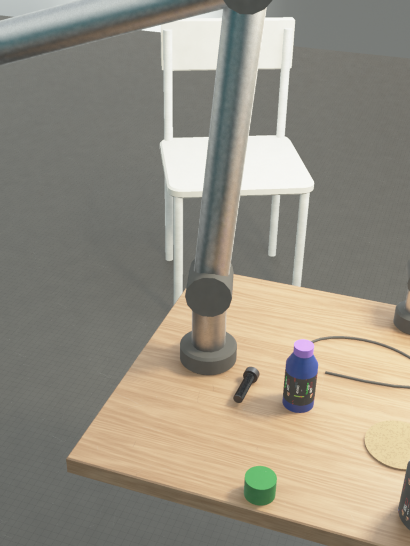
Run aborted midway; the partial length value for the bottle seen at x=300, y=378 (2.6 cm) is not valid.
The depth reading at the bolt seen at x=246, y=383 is 121.9 cm.
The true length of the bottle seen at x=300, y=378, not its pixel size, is 11.8 cm.
